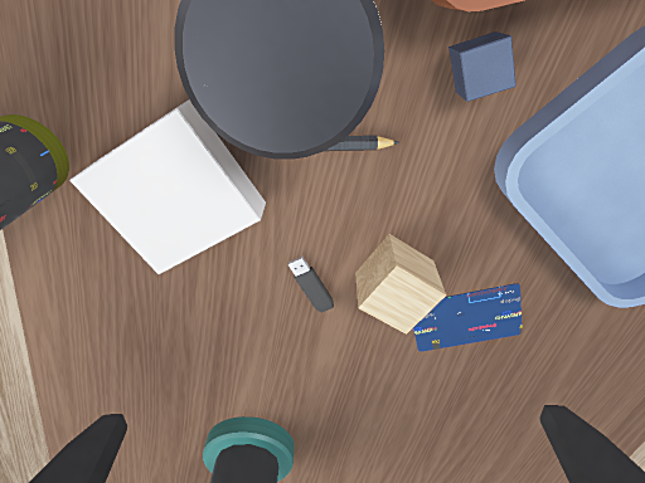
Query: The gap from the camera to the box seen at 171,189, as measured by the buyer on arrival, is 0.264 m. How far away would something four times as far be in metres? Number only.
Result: 1.056
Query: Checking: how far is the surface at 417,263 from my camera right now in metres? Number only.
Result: 0.297
